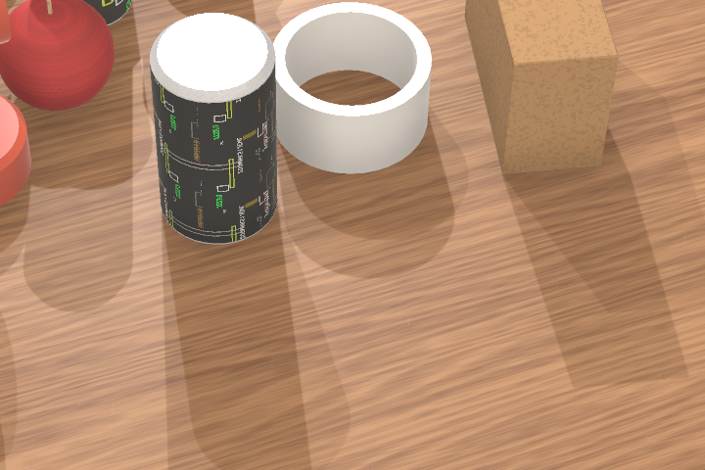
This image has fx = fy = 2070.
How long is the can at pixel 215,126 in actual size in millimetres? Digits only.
132
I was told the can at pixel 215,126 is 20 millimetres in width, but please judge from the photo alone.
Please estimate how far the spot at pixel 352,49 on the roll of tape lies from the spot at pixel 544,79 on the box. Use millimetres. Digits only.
145
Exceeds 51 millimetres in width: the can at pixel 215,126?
yes
